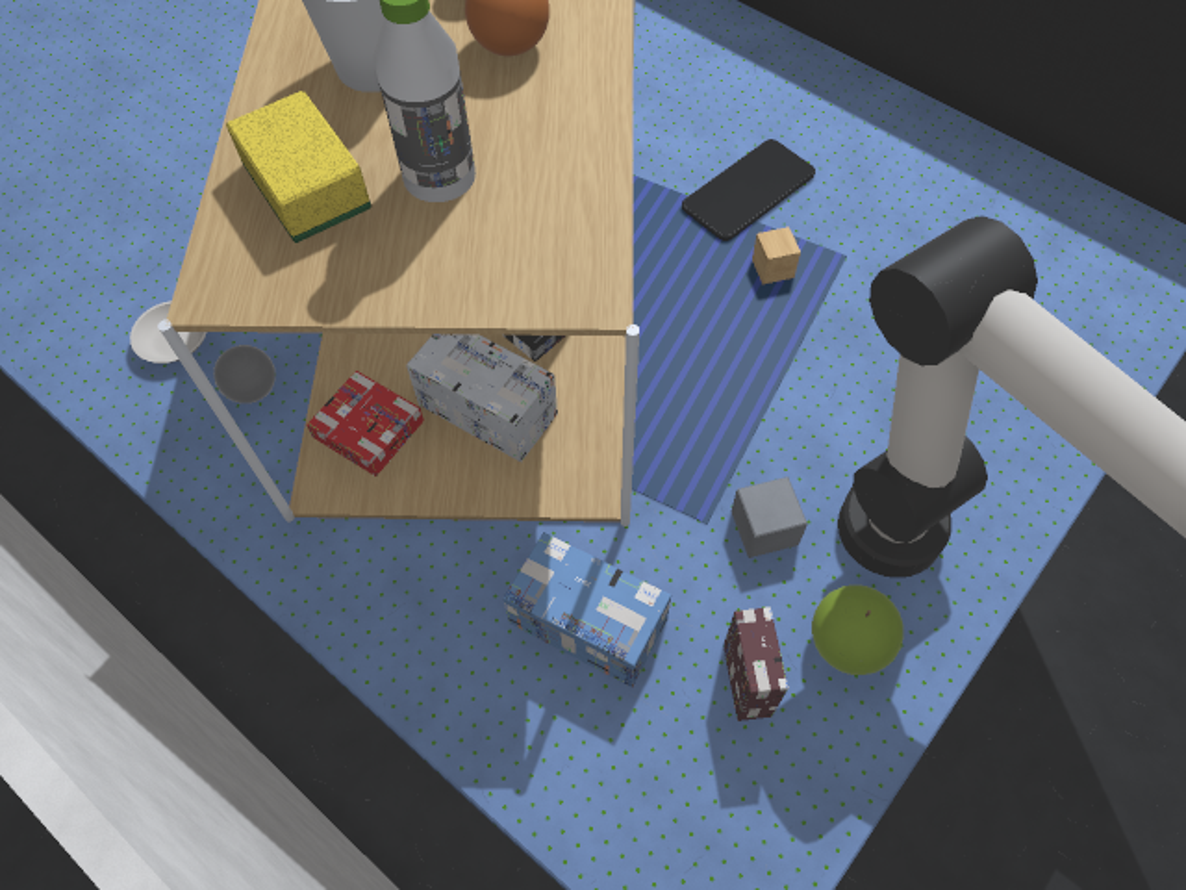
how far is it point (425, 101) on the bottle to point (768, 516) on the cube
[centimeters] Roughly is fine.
46
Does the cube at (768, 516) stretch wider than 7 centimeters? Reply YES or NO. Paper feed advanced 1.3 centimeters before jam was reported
NO
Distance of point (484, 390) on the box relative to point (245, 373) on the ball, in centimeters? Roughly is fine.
24
